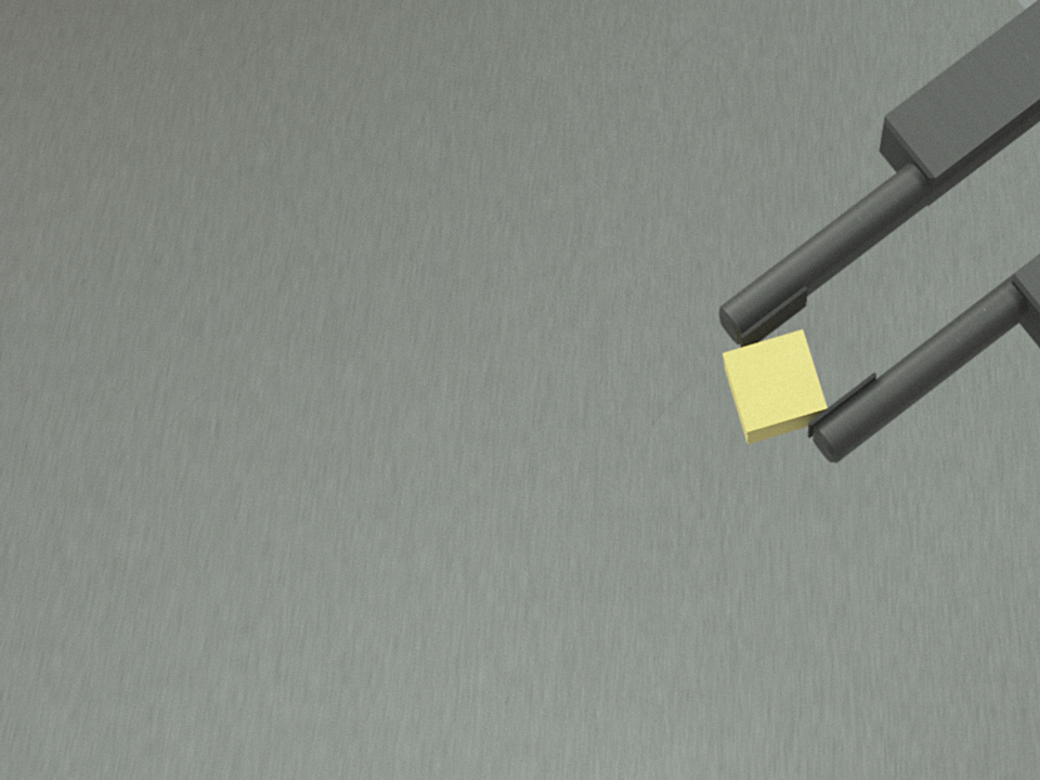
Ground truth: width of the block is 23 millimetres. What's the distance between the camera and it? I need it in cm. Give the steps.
Physical span = 2.3 cm, as given
Opposite edges: (735, 399), (816, 374)
Span in the image = sqrt((816 - 735)^2 + (399 - 374)^2) = 85 px
Focal length: about 2220 px
Depth = focal length * physical span / span in the image = 2220 * 2.3 / 85 = 60.1 cm
